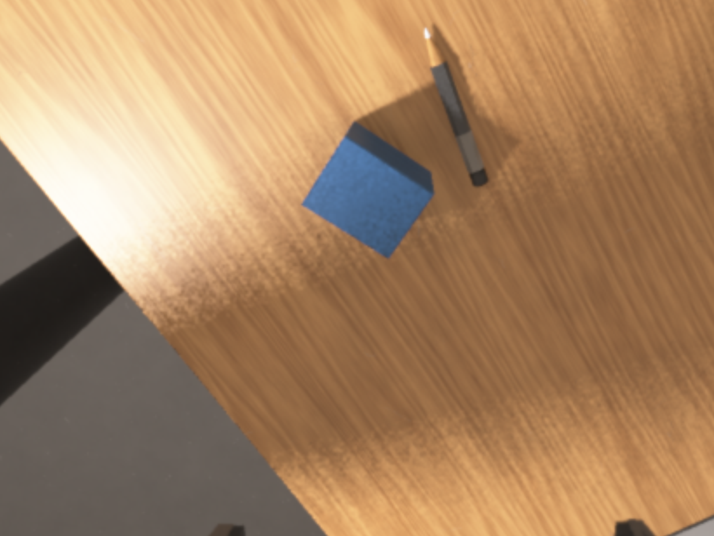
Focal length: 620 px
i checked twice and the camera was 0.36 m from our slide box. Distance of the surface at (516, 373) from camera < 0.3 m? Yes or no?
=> no
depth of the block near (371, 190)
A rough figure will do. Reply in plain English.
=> The range from the camera to the block near (371, 190) is 0.3 m.
